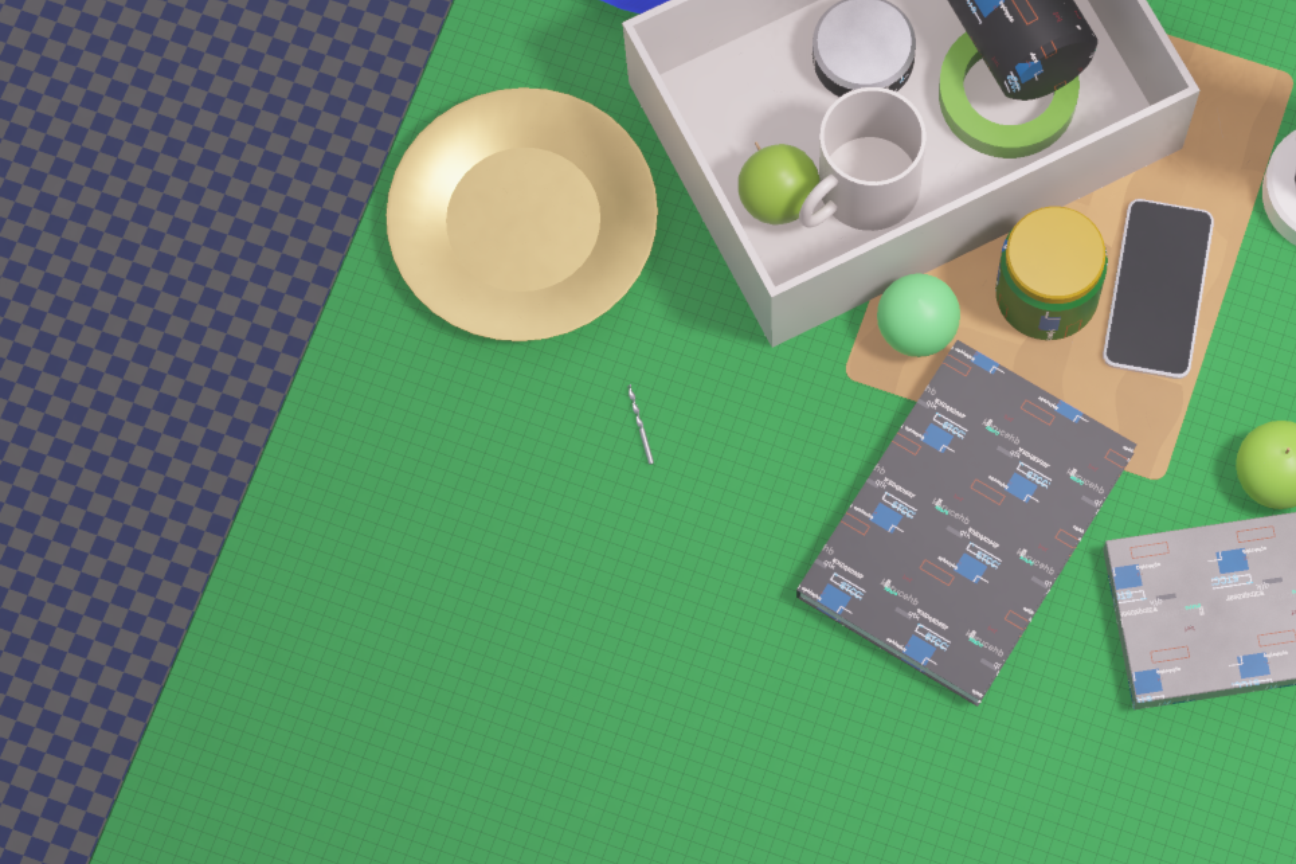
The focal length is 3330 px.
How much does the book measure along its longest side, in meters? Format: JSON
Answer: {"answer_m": 0.25}
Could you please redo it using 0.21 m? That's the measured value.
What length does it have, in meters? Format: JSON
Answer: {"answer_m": 0.21}
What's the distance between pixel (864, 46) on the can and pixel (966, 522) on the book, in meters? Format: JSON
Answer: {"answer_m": 0.35}
